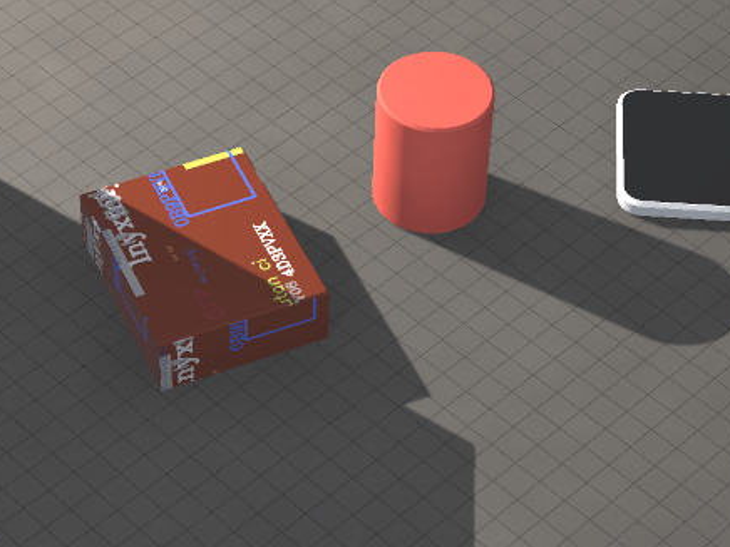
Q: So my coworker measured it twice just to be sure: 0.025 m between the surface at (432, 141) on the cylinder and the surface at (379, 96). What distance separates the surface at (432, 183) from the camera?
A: 0.861 m
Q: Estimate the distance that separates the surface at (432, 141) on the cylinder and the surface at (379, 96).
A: 0.025 m
